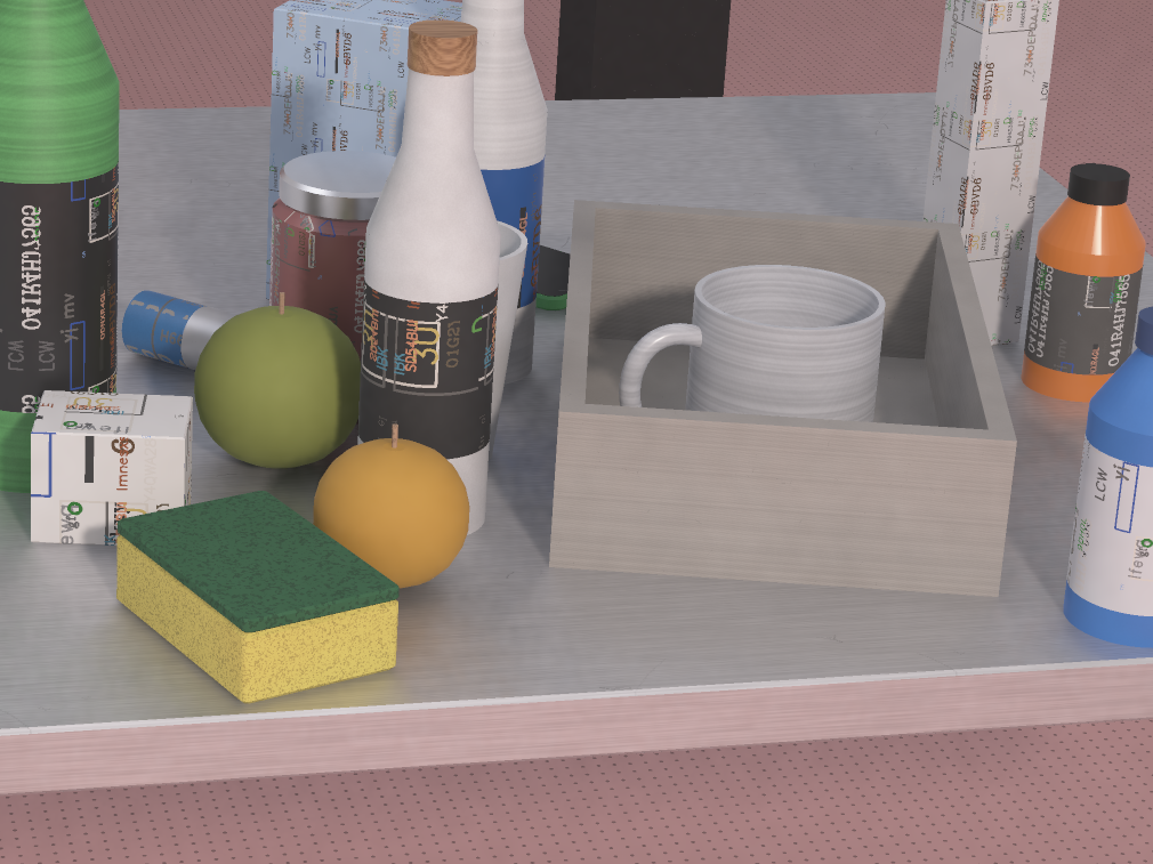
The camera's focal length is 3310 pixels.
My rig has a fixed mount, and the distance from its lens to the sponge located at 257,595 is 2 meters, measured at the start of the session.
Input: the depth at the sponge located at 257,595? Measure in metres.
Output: 2 meters.
